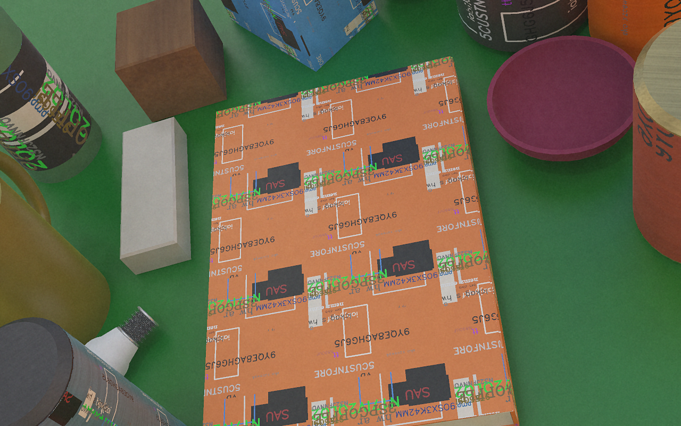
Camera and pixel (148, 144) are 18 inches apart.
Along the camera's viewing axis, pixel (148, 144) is 18 inches out.
